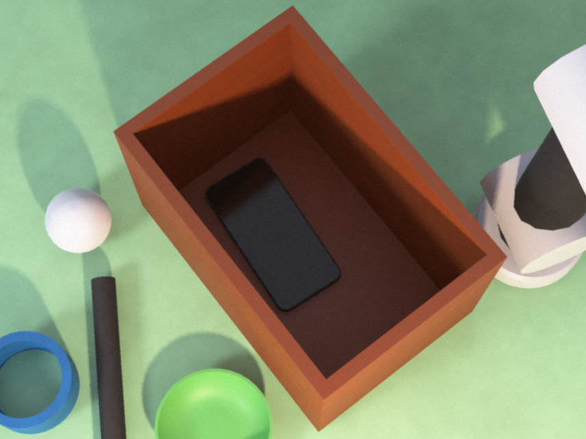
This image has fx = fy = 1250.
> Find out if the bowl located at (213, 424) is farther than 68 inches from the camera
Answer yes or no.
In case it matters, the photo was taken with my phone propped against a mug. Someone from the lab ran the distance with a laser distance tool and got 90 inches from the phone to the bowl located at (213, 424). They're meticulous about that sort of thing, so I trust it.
Yes
